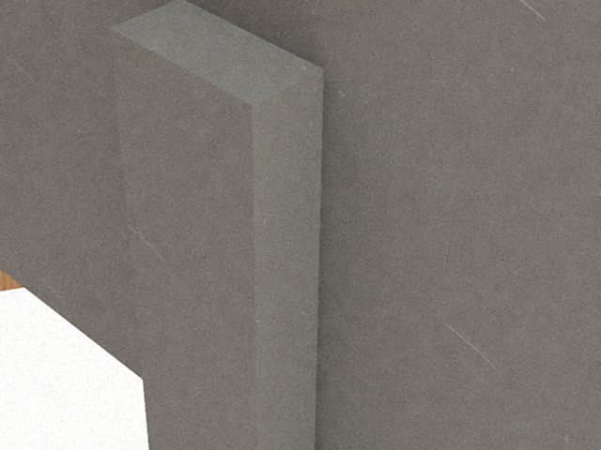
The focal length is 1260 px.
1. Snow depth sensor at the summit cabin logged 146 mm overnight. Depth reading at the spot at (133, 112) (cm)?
The depth is 34.4 centimetres.
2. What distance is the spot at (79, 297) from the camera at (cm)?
Depth: 48.2 centimetres.
